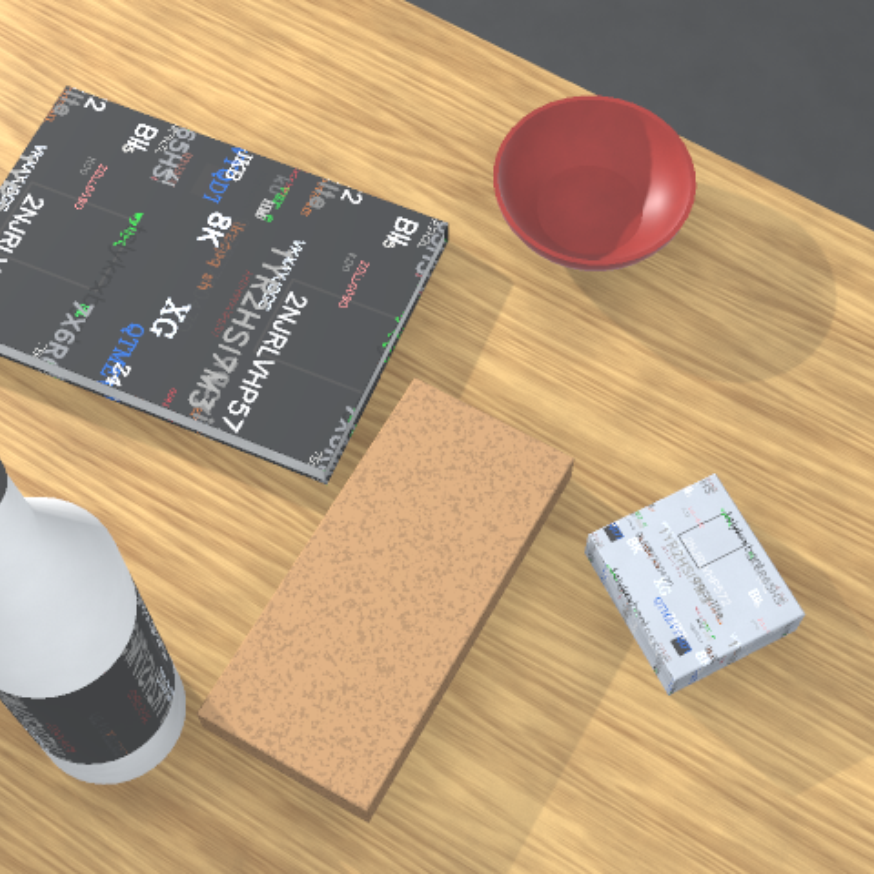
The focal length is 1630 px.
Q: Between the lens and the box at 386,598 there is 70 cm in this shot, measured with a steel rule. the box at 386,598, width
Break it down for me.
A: Distance from the camera = 70.0 cm (given)
Endpoints: (306, 544), (472, 642)
Apparent span = √((472 − 306)² + (642 − 544)²) = 193 px
Real span = distance from the camera × apparent span / focal length = 70.0 × 193 / 1630 = 8.3 cm
